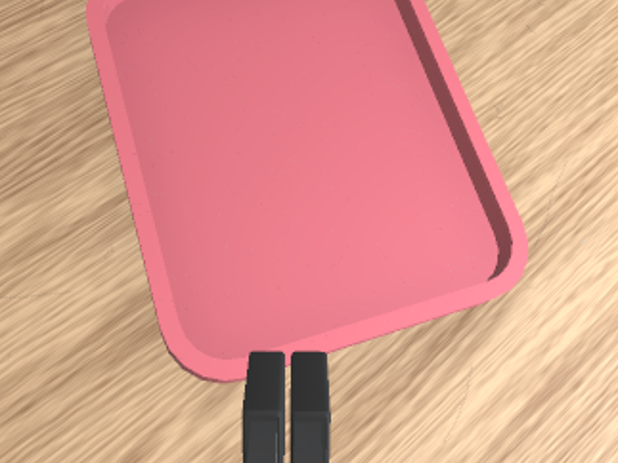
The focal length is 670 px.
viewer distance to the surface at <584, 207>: 304 mm
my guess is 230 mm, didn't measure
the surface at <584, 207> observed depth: 304 mm
